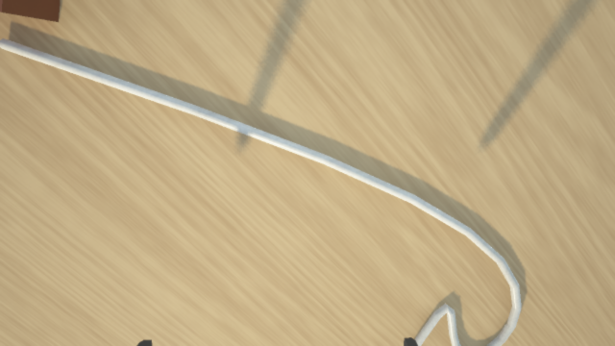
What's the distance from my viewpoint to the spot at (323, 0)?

I'd say 11.3 centimeters.

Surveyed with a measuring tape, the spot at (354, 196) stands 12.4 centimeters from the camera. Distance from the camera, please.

12.4 centimeters from the camera.

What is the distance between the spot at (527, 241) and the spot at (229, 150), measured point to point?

I get 11.7 centimeters.

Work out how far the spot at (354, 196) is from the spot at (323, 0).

It comes to 6.6 centimeters.

